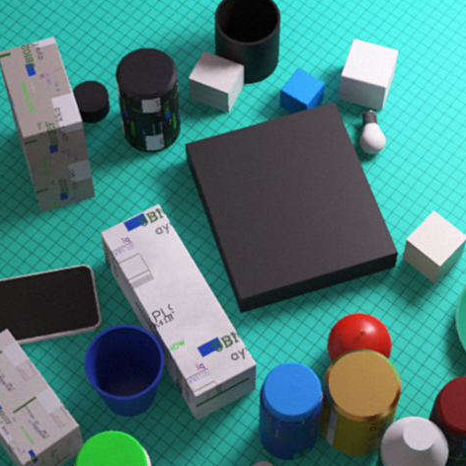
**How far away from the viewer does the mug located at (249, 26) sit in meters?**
1.7

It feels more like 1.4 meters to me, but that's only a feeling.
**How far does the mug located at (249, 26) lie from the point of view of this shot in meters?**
1.7

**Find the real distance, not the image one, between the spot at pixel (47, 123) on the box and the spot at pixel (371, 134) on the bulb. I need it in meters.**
0.4

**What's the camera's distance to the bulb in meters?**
1.7

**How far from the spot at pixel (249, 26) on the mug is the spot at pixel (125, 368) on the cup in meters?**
0.4

